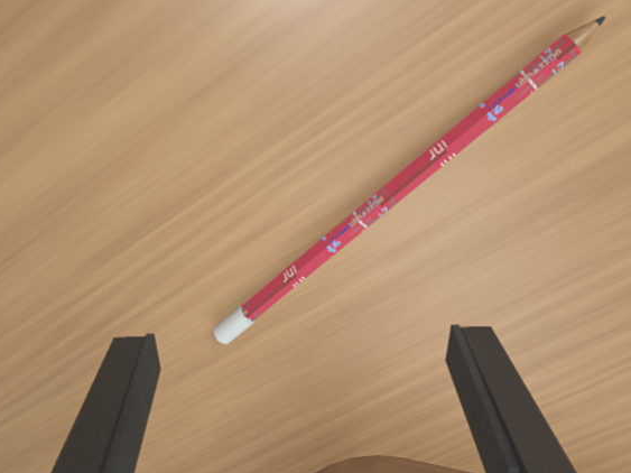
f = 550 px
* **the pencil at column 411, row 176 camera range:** 5.8 inches
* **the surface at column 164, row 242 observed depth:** 6.4 inches
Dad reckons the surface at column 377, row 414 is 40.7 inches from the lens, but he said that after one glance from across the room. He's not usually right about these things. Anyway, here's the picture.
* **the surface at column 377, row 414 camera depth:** 8.3 inches
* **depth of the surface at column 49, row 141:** 5.7 inches
